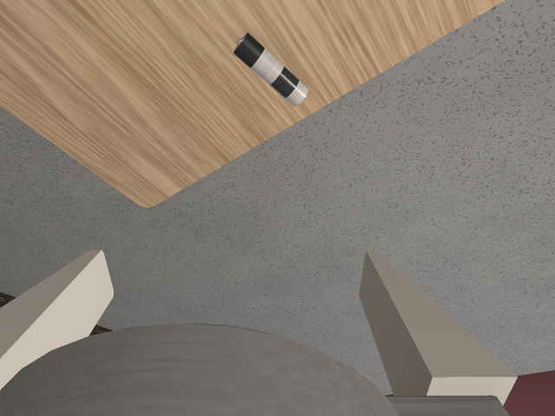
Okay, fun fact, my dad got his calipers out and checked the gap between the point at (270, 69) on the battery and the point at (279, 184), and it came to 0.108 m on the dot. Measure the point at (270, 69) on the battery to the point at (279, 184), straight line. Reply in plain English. It comes to 0.108 m.
